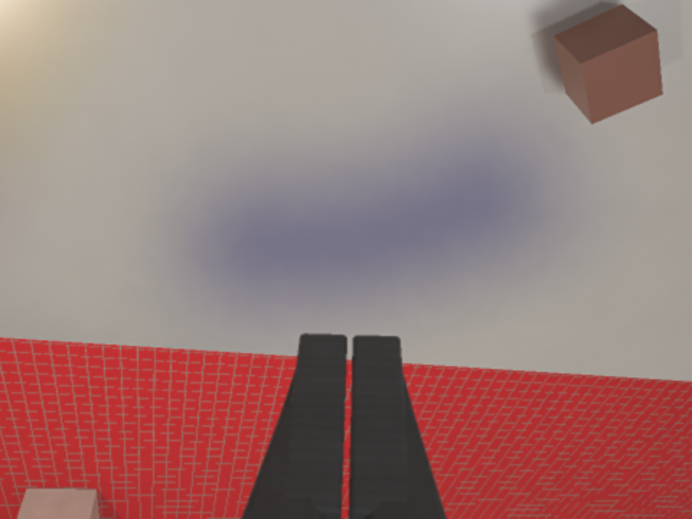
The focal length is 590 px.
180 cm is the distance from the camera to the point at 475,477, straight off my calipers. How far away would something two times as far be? That comes to 360 cm.
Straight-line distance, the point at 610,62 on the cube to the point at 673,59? 5.8 cm
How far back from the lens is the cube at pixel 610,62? Depth: 23.5 cm.
